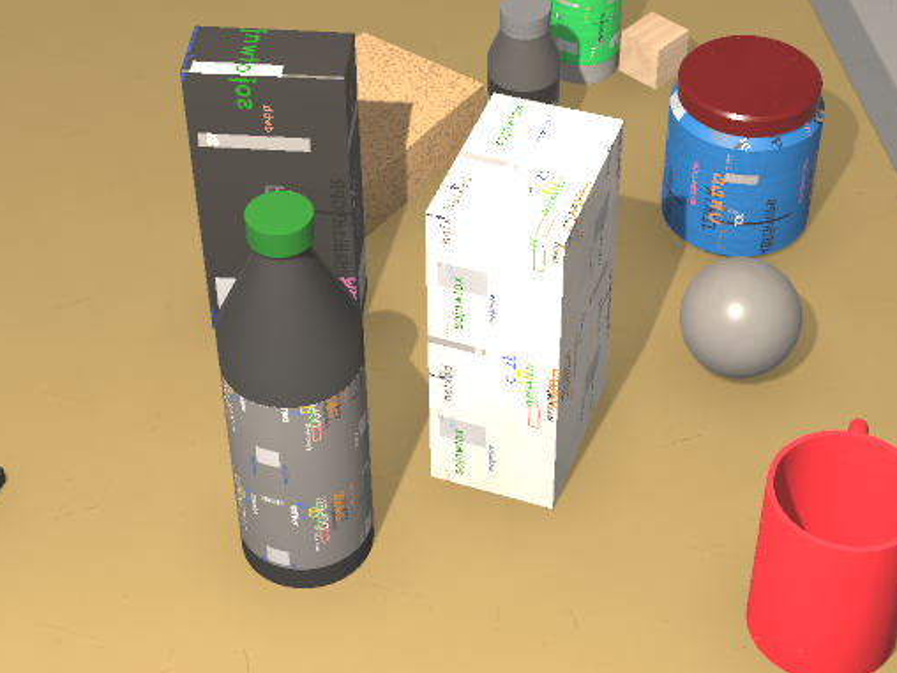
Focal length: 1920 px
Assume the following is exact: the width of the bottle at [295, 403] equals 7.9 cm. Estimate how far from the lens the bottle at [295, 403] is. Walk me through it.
Real span ~ 7.9 cm (given)
Edges: (222, 393), (365, 385)
Span in pixels = sqrt((365 - 222)**2 + (393 - 385)**2) = 143 px
Distance from the camera = focal length * real span / span in pixels = 1920 * 7.9 / 143 = 106.1 cm
